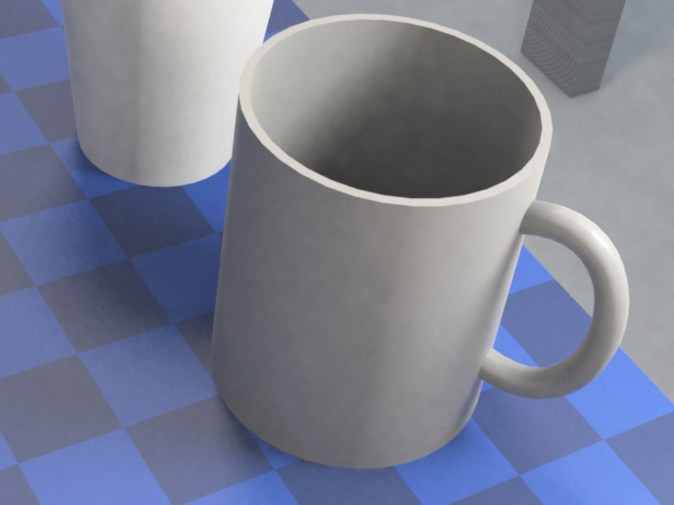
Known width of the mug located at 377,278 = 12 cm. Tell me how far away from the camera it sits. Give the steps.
Real size ≈ 12.0 cm (your figure)
Edges: (224, 226), (624, 269)
Size in the image = √((624 - 224)² + (269 - 226)²) = 402 px
Focal length ≈ 1520 px
Depth = focal length × real size / size in the image = 1520 × 12.0 / 402 = 45.4 cm
